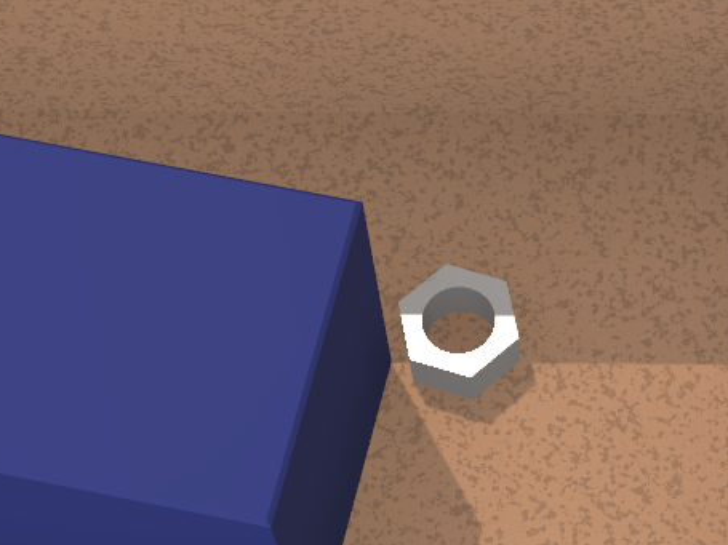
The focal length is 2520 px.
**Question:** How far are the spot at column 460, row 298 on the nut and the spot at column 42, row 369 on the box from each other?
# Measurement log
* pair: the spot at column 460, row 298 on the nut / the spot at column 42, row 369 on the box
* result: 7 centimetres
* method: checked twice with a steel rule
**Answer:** 7 centimetres

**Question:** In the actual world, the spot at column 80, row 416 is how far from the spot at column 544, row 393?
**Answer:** 7.5 centimetres

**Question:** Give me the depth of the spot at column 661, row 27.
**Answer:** 33.6 centimetres

